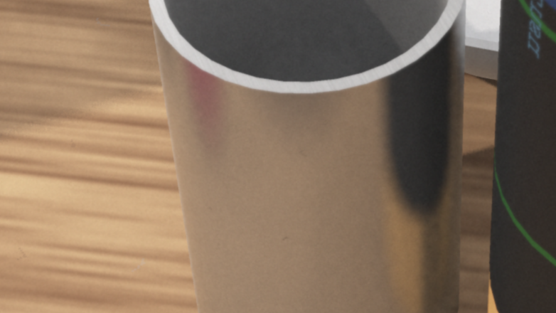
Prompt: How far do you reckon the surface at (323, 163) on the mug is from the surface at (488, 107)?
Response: 13.7 centimetres

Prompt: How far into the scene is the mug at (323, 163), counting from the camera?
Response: 36.7 centimetres

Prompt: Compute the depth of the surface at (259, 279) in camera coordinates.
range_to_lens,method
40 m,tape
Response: That 40 m doesn't fit this picture. I'd estimate 40.1 centimetres.

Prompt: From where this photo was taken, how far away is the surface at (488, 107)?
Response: 49.4 centimetres

